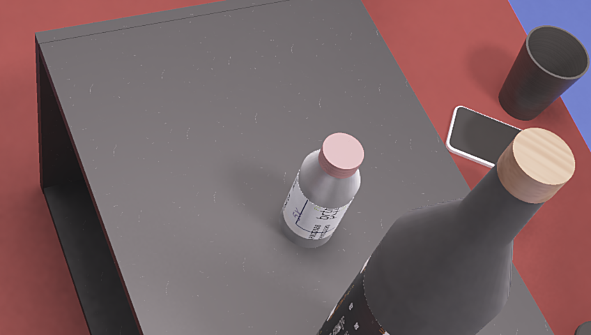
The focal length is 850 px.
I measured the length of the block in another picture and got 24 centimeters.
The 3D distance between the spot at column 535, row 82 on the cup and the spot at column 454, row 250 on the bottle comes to 70 centimeters.
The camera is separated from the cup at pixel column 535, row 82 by 107 centimeters.
